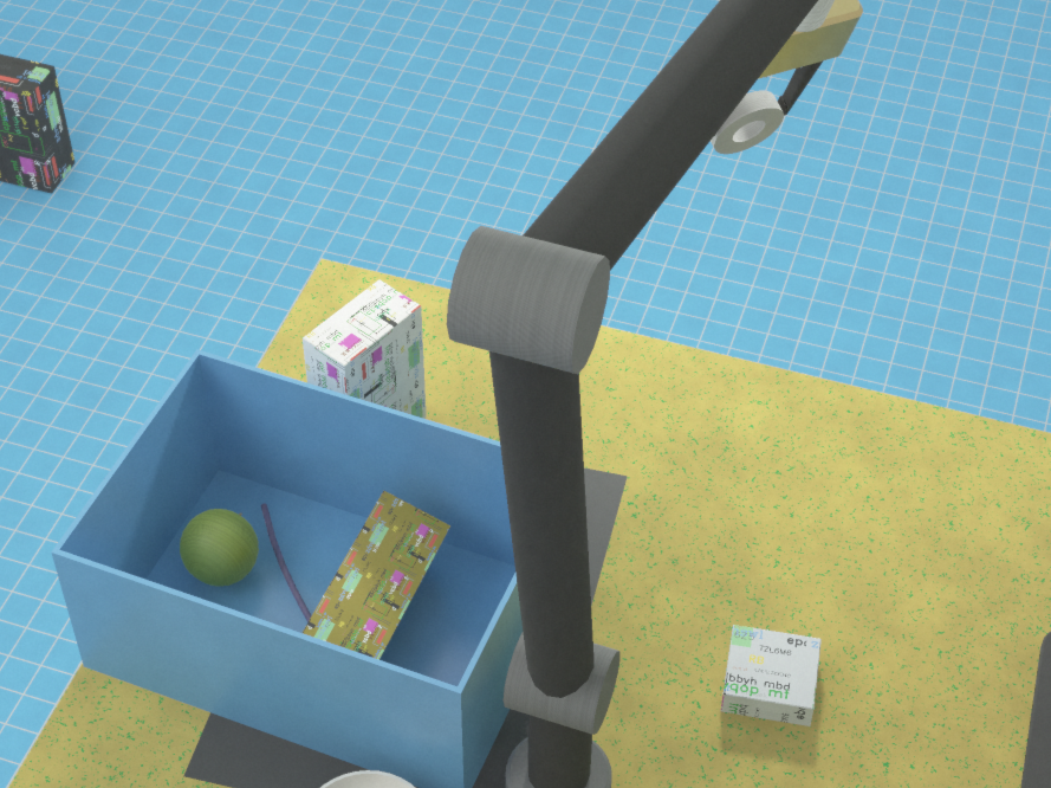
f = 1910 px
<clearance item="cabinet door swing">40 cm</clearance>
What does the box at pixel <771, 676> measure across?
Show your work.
Distance from the camera ≈ 170.8 cm
Edges: (727, 668), (816, 682)
Apparent size = √((816 - 727)² + (682 - 668)²) = 90 px
Physical size = distance from the camera · apparent size / focal length = 170.8 · 90 / 1910 = 8.0 cm
